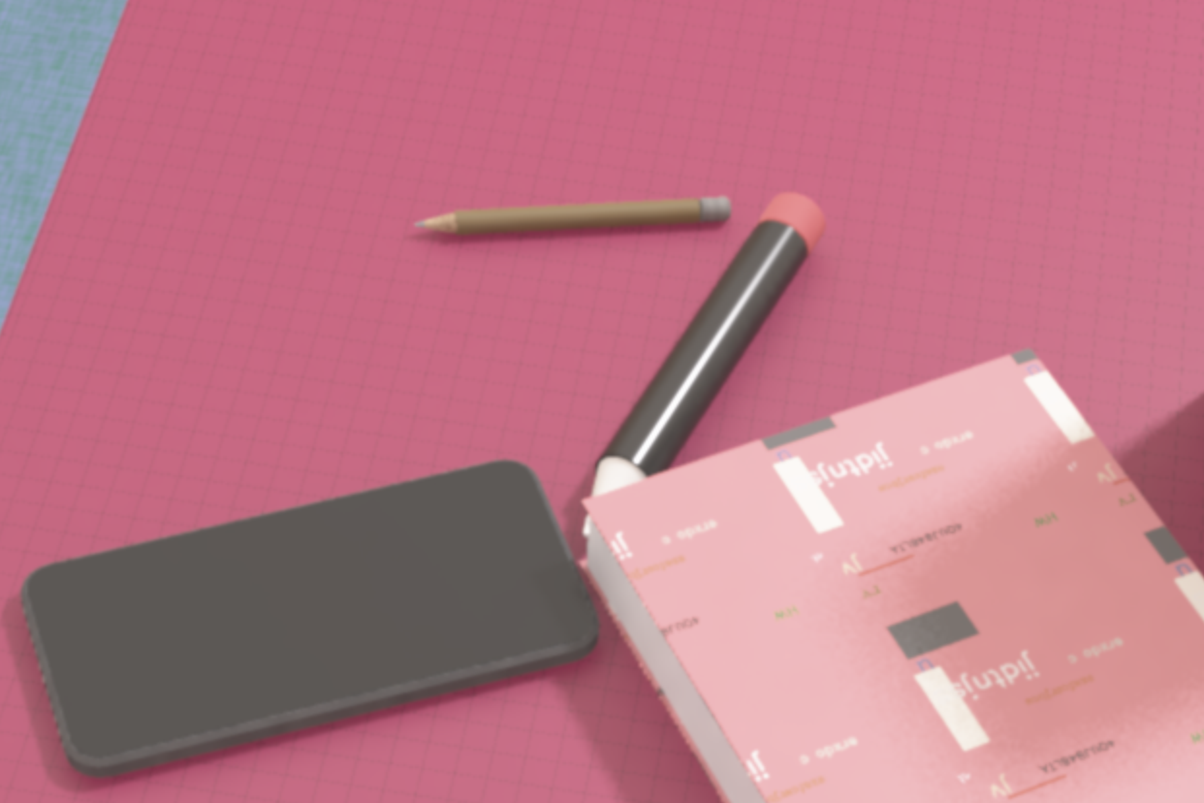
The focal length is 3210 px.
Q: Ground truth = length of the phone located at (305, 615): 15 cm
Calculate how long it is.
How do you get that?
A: True span: about 15.0 cm (as stated)
So the length is 15.0 cm.
